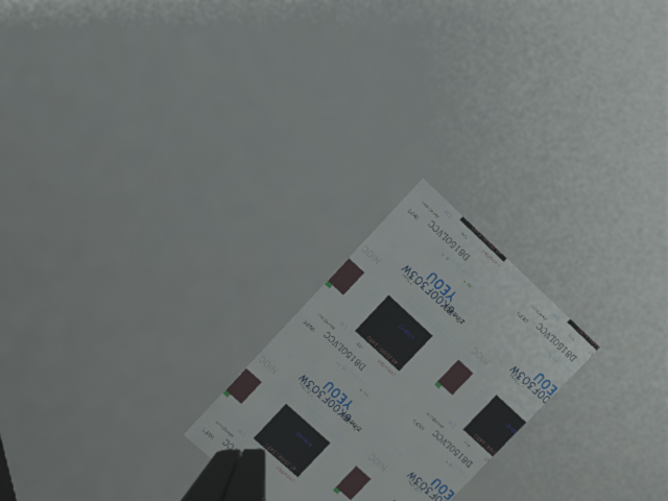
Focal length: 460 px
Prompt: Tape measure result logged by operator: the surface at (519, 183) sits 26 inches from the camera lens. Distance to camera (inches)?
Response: It's 26 inches away.

